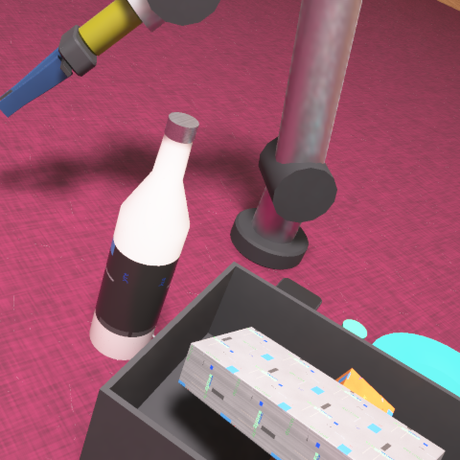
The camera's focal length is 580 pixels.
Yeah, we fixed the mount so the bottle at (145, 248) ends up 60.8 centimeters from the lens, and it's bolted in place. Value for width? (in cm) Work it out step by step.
Depth = 60.8 cm, as given
Edges: (116, 227), (183, 244)
Size in pixels = √((183 − 116)² + (244 − 227)²) = 69 px
Real size = depth × size in pixels / focal length = 60.8 × 69 / 580 = 7.2 cm
